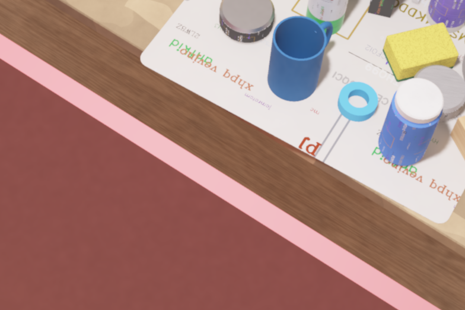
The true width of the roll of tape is 0.2 feet.
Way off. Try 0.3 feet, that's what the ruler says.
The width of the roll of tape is 0.3 feet.
